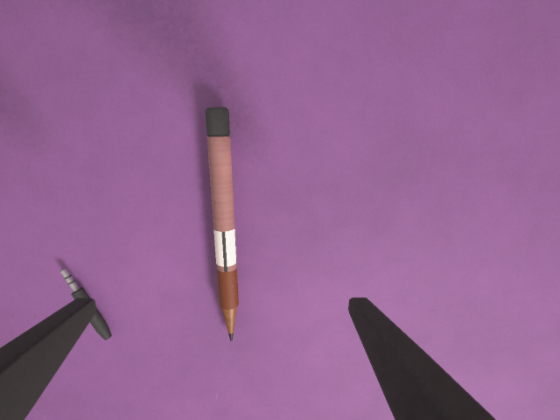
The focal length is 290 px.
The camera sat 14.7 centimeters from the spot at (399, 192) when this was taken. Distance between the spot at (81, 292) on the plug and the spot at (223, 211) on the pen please 9.4 centimeters
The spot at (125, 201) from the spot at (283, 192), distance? 8 centimeters
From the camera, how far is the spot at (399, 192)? 14.7 centimeters
